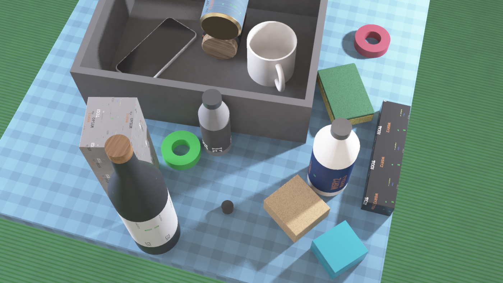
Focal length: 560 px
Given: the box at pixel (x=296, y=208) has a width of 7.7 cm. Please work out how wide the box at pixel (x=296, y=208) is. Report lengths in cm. From what you told me, 7.7 cm.
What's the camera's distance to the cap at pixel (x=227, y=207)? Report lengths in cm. The camera is 89.3 cm from the cap at pixel (x=227, y=207).
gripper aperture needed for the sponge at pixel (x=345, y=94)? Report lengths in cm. 7.6 cm wide.
